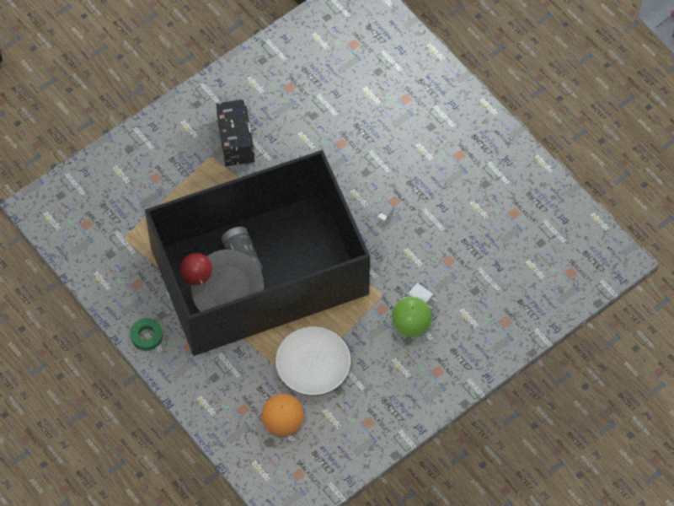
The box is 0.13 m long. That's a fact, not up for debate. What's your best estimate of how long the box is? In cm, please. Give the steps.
True size = 13.0 cm, as given
Answer: 13.0 cm
